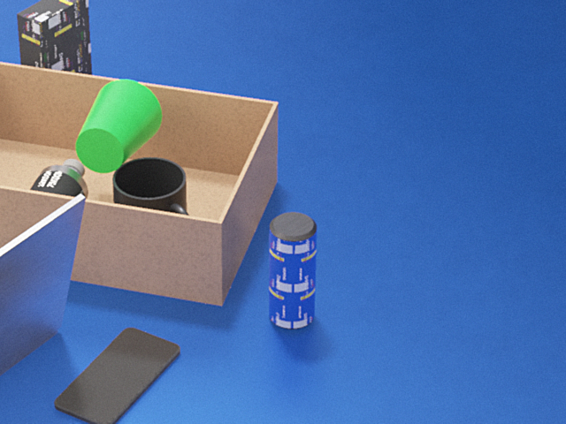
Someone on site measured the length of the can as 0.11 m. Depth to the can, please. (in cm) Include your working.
Real size = 11.0 cm (given)
Edges: (290, 329), (294, 212)
Apparent size = √((294 − 290)² + (329 − 212)²) = 117 px
Focal length ≈ 1900 px
Depth = focal length × real size ÷ apparent size = 1900 × 11.0 ÷ 117 = 178.6 cm
